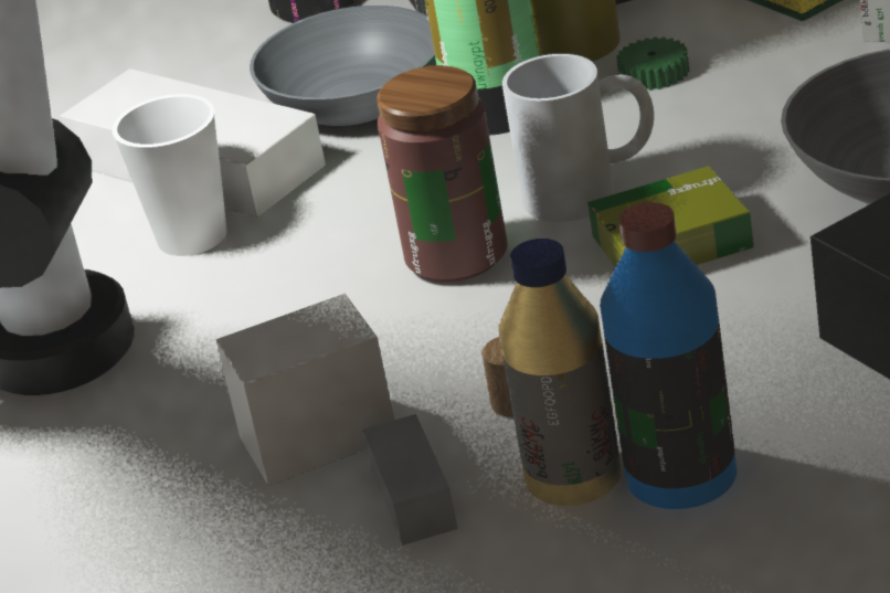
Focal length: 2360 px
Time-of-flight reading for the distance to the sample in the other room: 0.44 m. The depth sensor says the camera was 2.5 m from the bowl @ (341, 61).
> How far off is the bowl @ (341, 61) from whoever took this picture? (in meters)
2.5 m
